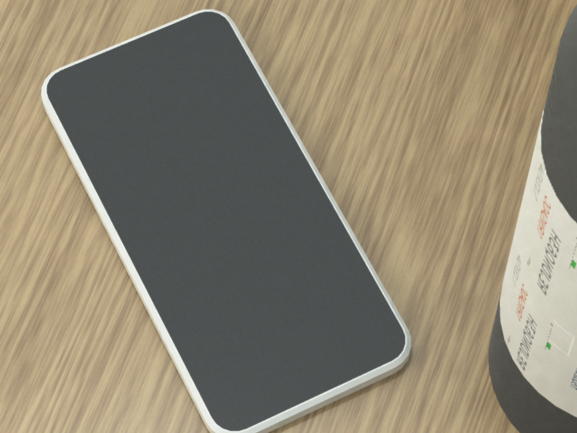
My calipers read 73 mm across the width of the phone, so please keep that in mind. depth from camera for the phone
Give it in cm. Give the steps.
Physical span ≈ 7.3 cm (from the question)
Opposite edges: (127, 271), (319, 173)
Span in the image = √((319 - 127)² + (271 - 173)²) = 216 px
Focal length ≈ 2040 px
Depth = focal length × physical span / span in the image = 2040 × 7.3 / 216 = 68.9 cm
